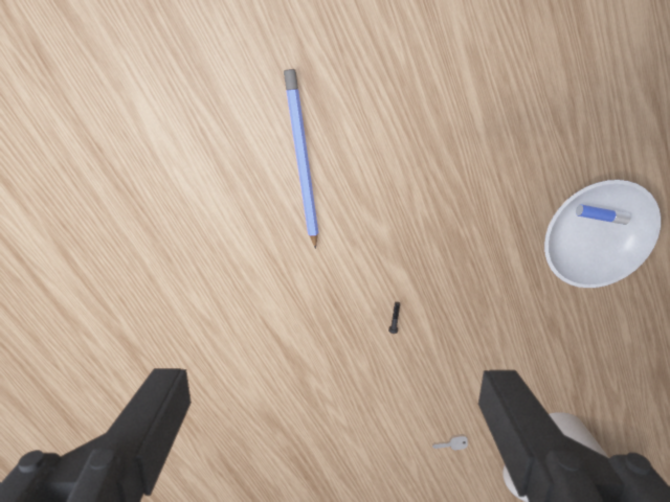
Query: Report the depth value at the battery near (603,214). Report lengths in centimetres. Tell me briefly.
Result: Maybe 36.8 centimetres.
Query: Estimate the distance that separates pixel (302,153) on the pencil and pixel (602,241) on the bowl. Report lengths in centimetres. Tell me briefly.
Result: Looks like 28 centimetres.
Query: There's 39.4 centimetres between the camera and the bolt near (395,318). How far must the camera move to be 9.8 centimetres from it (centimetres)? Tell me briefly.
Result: That comes to 29.6 centimetres.
